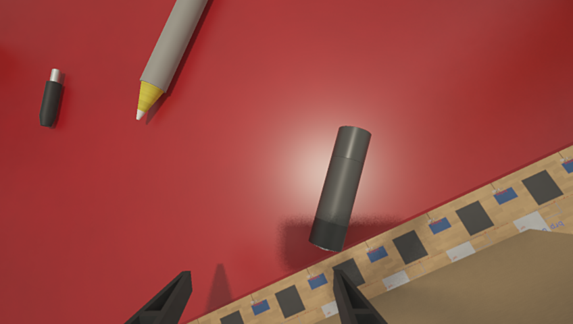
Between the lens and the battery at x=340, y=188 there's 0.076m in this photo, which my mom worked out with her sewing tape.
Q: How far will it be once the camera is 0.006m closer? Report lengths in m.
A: 0.07
